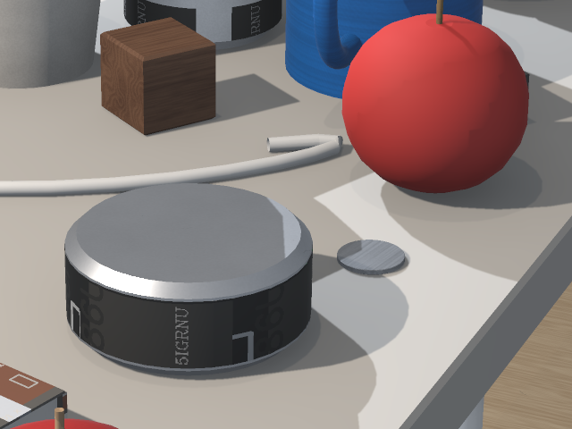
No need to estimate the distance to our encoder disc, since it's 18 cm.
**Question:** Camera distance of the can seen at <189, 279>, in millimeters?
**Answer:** 793mm

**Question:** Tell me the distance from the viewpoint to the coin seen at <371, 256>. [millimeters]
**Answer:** 883mm

